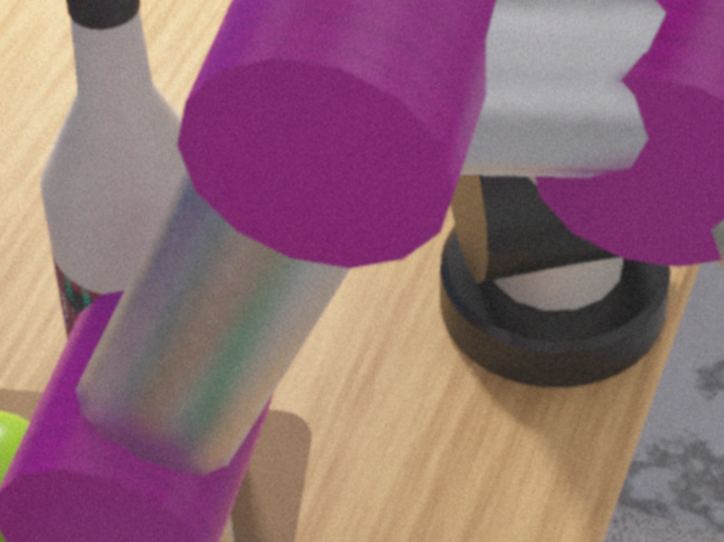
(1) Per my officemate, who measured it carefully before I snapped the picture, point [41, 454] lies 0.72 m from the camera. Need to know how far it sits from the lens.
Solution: 0.72 m
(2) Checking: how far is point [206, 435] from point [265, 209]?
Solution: Around 0.128 m
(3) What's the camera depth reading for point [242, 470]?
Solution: Around 0.752 m
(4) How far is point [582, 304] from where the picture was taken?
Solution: Around 0.973 m
